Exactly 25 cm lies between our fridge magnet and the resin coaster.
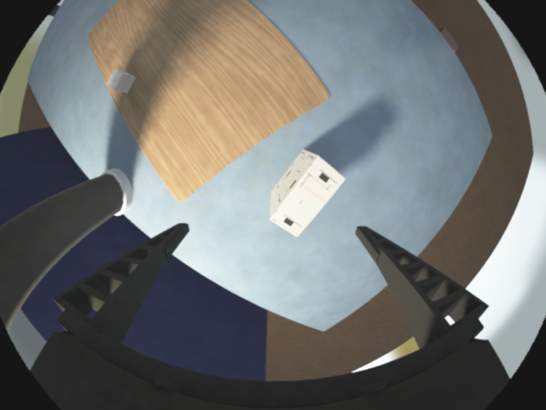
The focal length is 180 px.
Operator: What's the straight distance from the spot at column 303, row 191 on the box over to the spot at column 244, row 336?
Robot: 63.1 cm.
